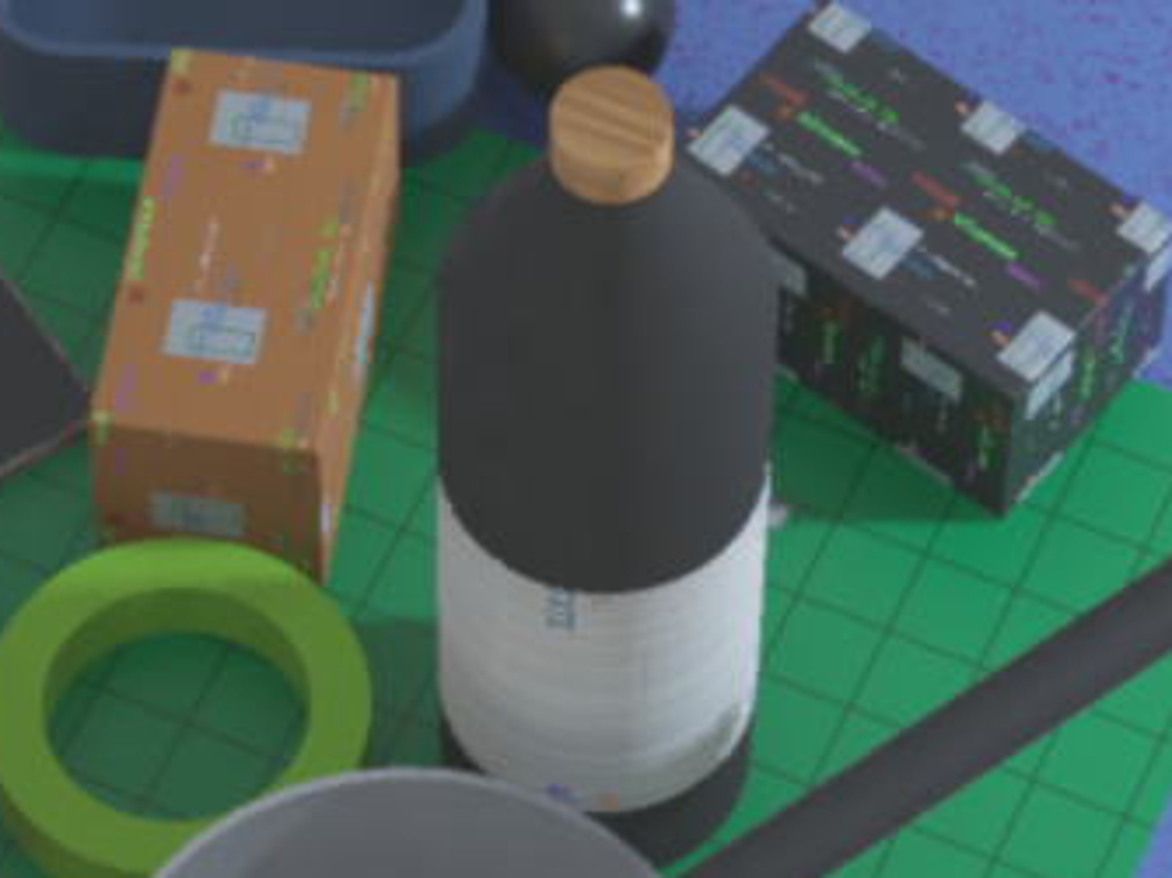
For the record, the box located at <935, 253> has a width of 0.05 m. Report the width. 0.05 m
